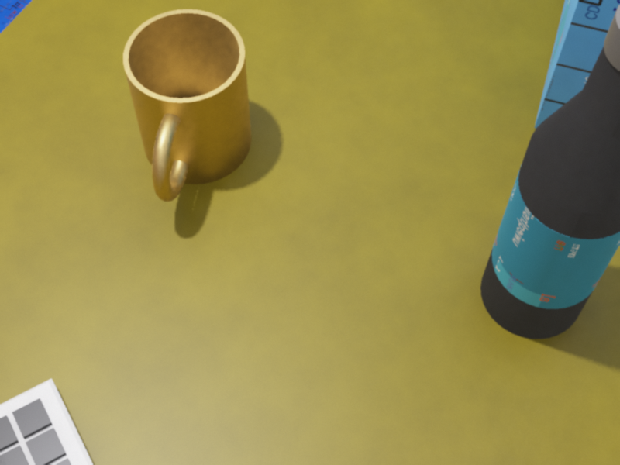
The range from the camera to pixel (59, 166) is 61.1 cm.
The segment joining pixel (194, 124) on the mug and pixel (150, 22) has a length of 6.8 cm.
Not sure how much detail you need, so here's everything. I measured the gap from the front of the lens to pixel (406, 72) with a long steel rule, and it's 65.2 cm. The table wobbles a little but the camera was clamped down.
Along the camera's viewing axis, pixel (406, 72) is 65.2 cm out.
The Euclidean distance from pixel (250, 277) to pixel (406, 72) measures 18.8 cm.
